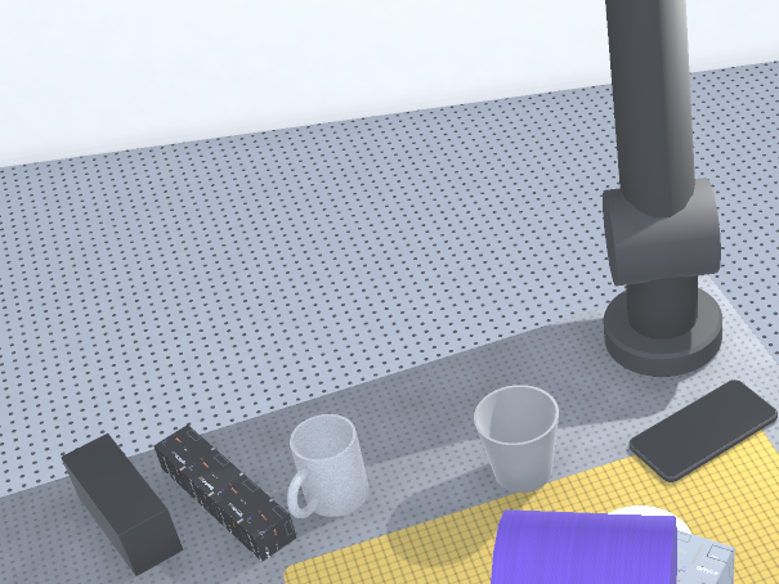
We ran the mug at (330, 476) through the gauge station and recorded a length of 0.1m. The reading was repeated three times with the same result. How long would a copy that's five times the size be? 0.5m.
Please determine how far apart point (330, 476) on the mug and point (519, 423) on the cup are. Approx. 0.2m.
